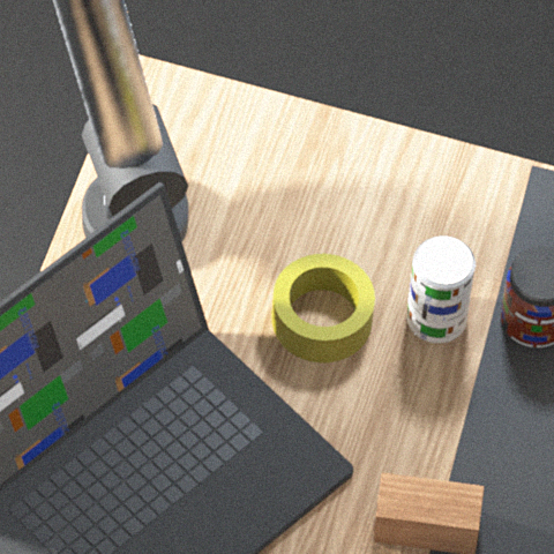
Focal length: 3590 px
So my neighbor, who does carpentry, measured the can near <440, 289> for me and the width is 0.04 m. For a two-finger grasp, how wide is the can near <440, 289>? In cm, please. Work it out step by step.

Actual span = 4.0 cm, as given
There's nothing to calculate: the width is 4.0 cm.
